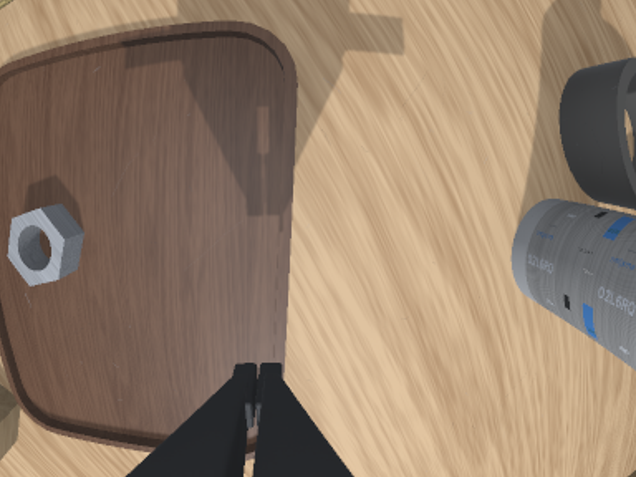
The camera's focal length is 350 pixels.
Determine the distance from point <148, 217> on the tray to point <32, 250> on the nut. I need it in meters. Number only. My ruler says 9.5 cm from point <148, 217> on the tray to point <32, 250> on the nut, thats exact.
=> 0.095
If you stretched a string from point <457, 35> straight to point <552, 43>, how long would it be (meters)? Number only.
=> 0.09
